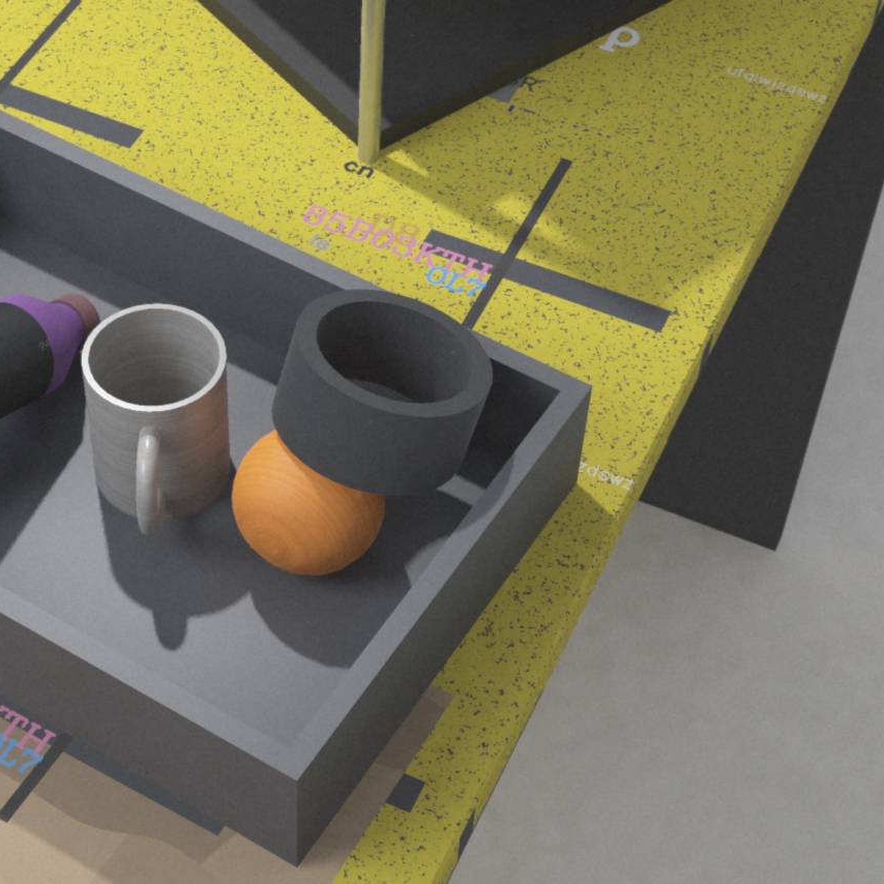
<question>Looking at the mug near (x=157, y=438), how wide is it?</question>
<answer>6.7 centimeters, roughly.</answer>
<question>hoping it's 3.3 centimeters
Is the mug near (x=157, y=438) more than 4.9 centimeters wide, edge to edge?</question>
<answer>Yes</answer>
